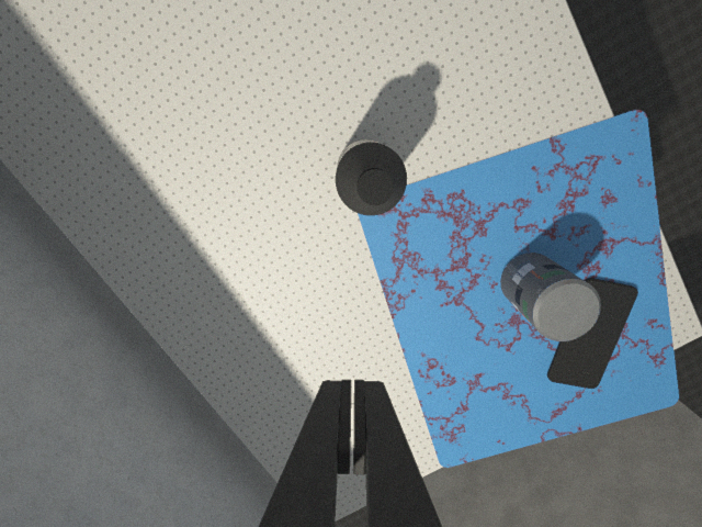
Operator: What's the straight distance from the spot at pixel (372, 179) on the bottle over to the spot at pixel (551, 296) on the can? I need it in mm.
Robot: 246
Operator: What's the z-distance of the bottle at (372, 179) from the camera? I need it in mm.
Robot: 357
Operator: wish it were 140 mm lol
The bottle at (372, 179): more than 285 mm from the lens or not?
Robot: Yes
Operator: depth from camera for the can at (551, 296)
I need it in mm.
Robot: 462
